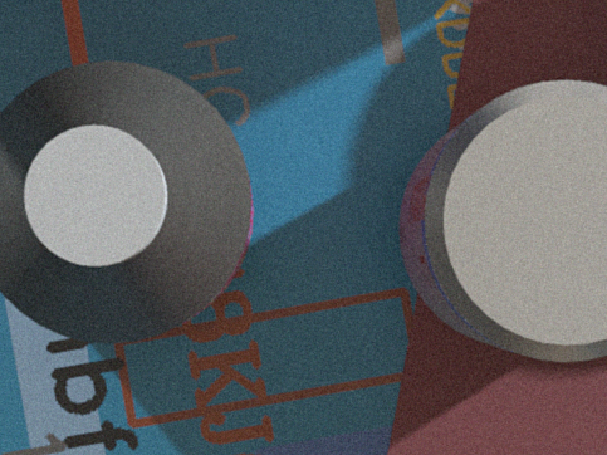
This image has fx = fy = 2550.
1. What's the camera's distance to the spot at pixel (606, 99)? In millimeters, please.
595
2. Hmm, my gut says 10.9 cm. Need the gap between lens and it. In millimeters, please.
595
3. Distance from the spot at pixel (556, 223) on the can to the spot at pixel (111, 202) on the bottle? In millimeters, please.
113
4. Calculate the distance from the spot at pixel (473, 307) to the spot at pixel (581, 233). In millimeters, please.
30
